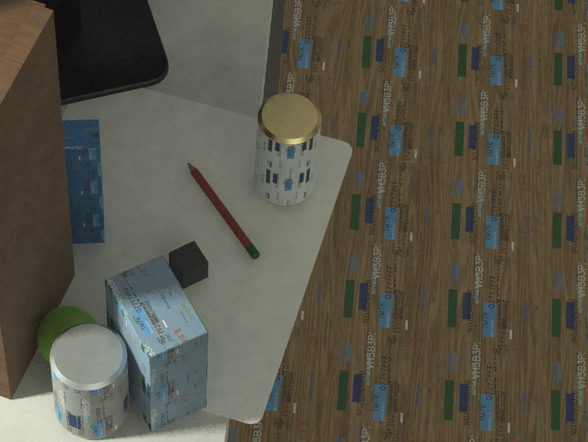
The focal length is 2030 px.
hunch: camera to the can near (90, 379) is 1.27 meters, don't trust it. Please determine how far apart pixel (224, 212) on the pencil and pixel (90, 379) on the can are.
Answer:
Roughly 0.3 meters.
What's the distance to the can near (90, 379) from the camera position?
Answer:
Roughly 1.92 meters.
